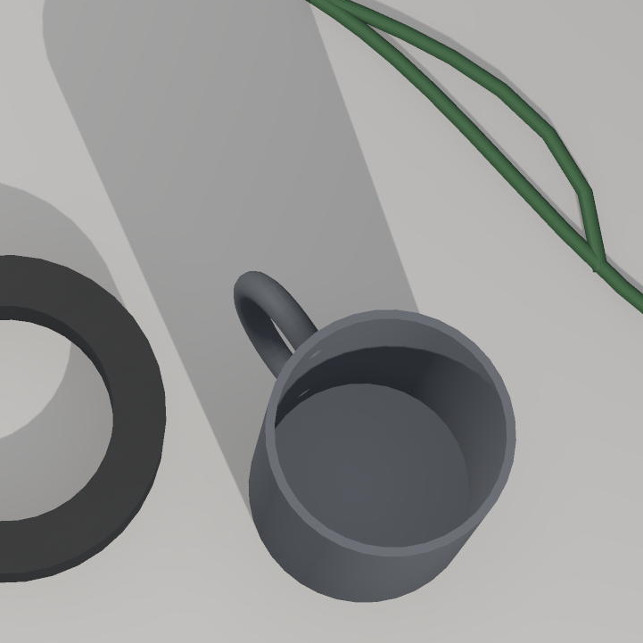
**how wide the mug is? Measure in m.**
0.08

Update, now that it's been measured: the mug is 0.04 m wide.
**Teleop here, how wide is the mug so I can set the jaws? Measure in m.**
0.04

